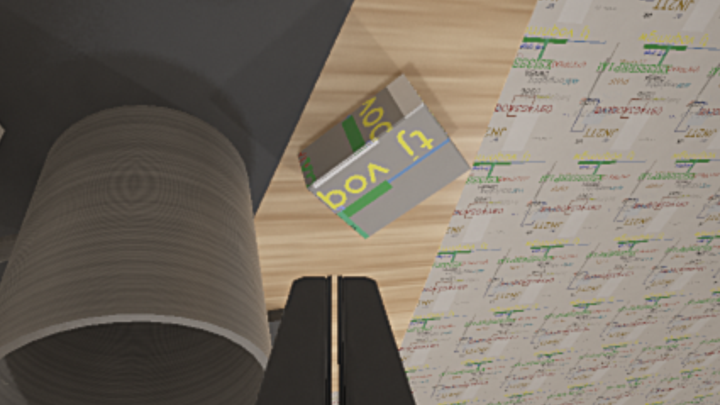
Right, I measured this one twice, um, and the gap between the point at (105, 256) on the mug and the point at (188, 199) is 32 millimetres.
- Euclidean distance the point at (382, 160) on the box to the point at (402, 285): 116 millimetres
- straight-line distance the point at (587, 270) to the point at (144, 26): 1516 millimetres
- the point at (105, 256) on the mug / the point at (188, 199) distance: 32 millimetres
